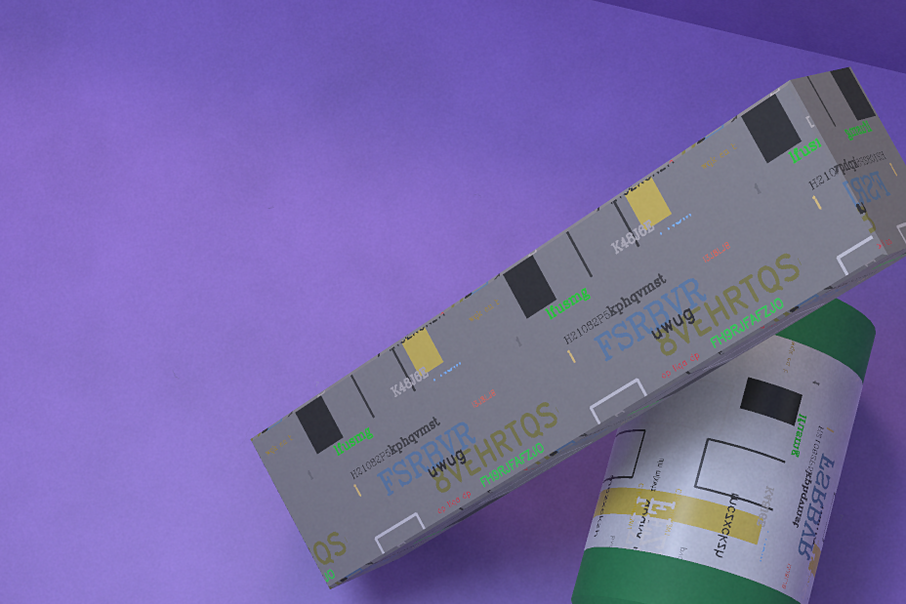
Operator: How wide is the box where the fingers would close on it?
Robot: 4.7 centimetres.
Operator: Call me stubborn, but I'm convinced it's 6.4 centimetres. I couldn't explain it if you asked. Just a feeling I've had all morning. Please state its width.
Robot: 4.7 centimetres.
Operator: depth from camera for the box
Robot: 59.2 centimetres.
